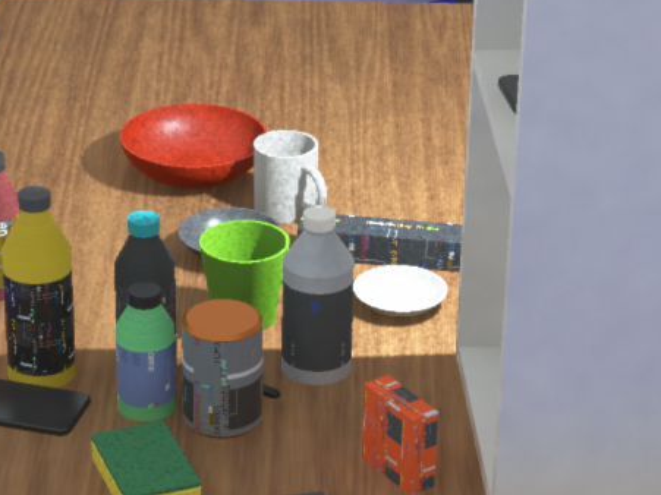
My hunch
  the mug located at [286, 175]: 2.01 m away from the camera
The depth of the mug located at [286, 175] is 2.51 m.
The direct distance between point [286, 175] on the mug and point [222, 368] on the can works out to 0.44 m.
